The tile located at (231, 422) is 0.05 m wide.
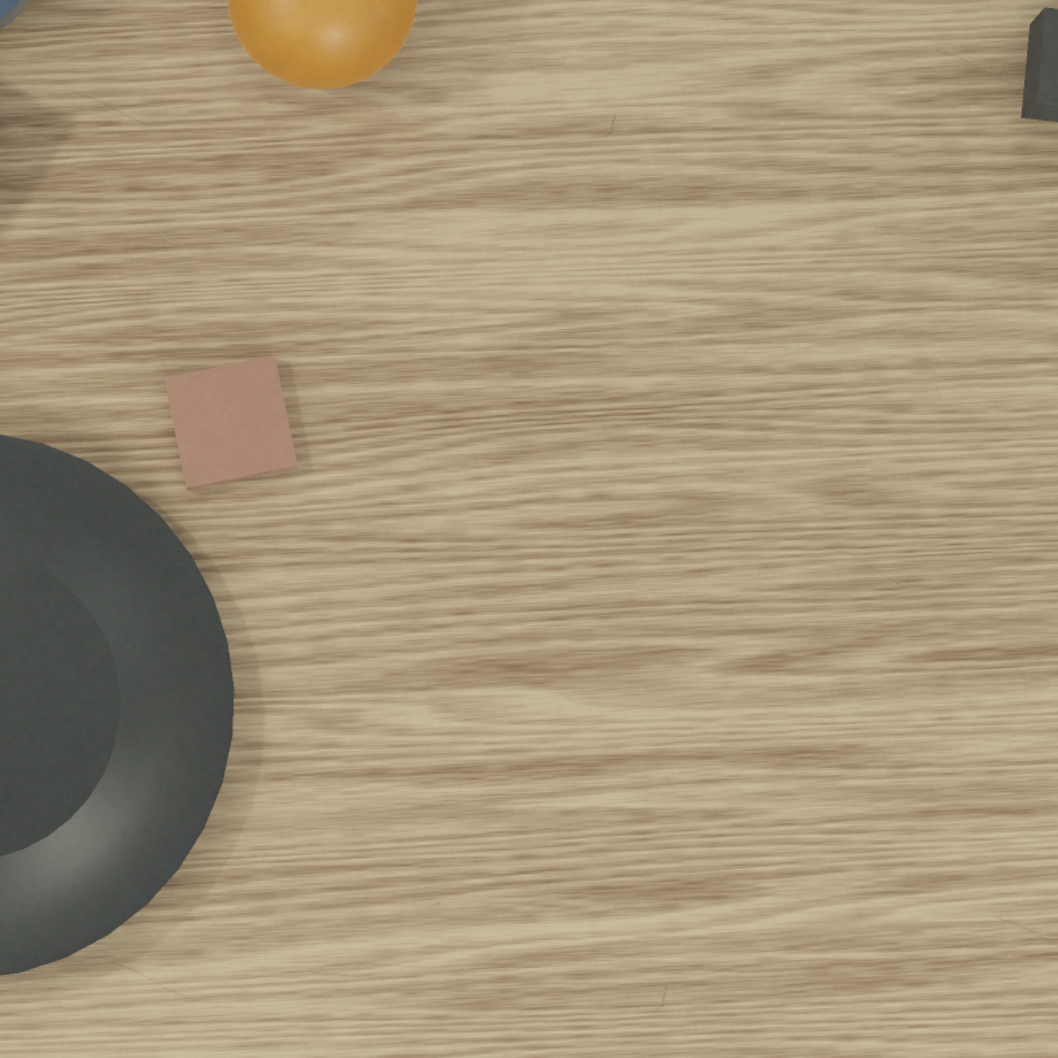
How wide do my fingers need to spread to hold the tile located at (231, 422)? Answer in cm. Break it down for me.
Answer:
True size = 5.0 cm (from the question)
Answer: 5.0 cm
